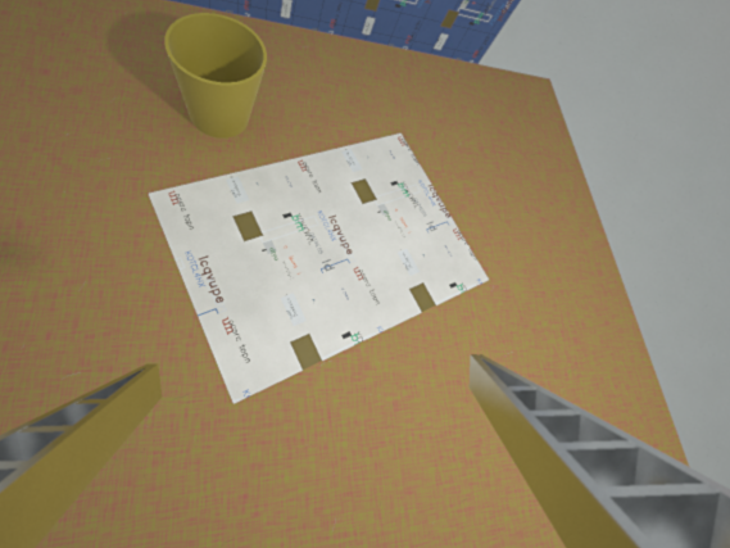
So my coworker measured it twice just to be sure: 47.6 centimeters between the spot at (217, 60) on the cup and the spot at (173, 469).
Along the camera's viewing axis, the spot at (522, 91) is 75.9 centimeters out.
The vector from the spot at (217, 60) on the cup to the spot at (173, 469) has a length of 47.6 centimeters.
